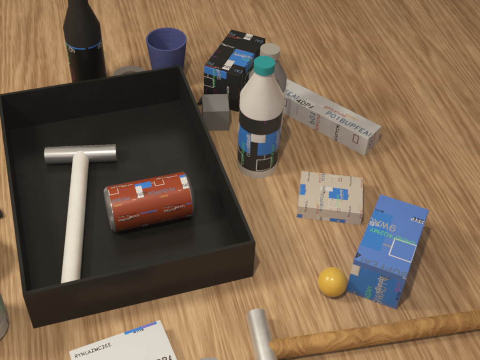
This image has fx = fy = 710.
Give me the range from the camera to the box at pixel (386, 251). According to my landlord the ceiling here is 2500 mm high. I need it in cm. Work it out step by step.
Real size ≈ 7.0 cm
Edge pixels: (360, 242), (412, 259)
Size in pixels = √((412 − 360)² + (259 − 242)²) = 55 px
Distance = focal length × real size ÷ size in pixels = 710 × 7.0 ÷ 55 = 90.4 cm
